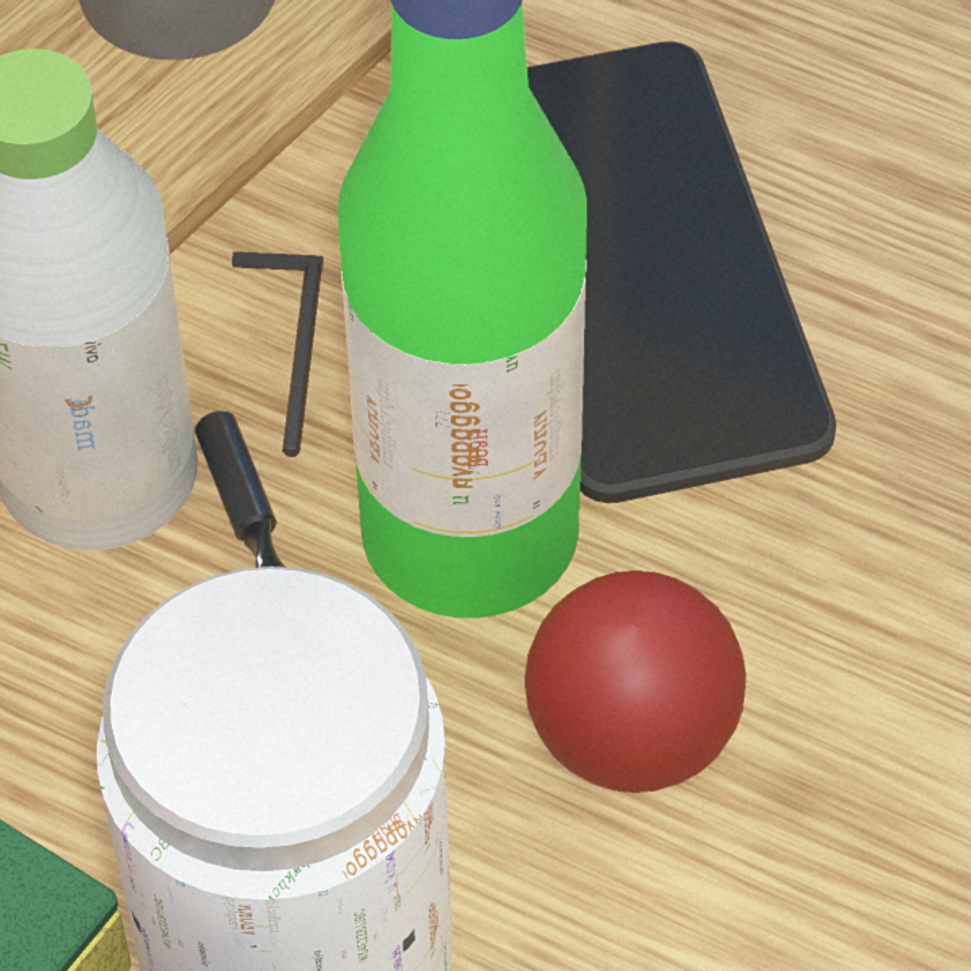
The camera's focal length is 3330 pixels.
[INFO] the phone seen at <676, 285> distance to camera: 951 millimetres
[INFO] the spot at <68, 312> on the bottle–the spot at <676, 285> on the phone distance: 202 millimetres
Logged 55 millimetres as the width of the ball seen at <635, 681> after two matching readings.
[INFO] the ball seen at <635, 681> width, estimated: 55 millimetres
